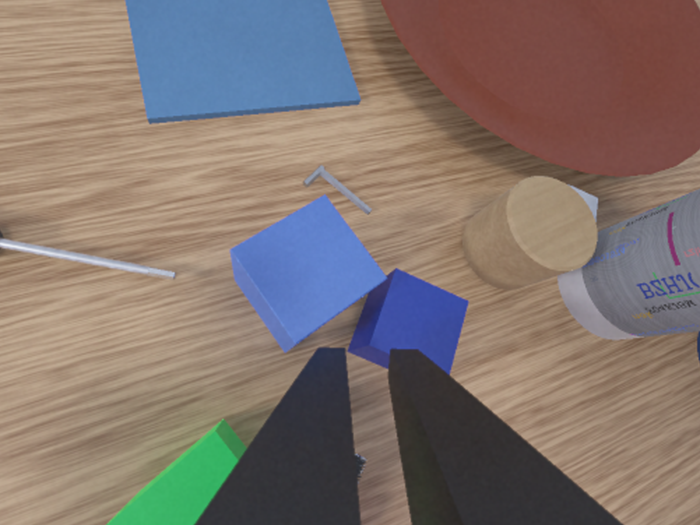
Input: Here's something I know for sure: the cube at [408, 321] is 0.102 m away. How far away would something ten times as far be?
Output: 1.02 m.
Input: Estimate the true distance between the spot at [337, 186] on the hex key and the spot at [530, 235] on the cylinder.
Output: 0.067 m.
